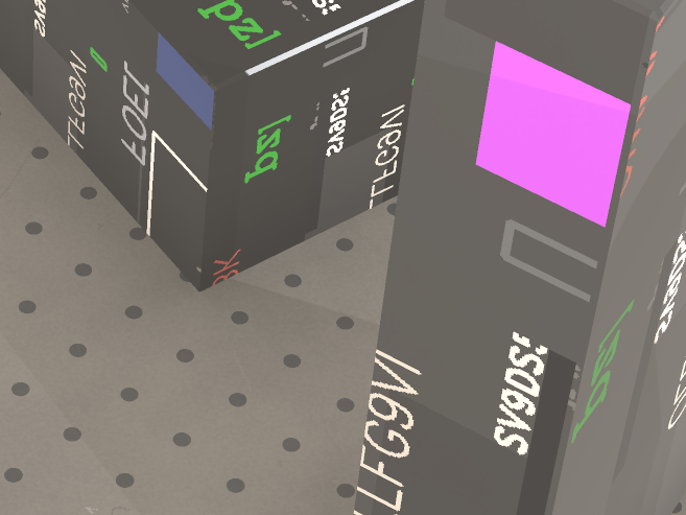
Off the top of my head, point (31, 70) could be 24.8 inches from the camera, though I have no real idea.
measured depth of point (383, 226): 27 inches
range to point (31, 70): 27.3 inches
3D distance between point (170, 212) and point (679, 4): 8.7 inches
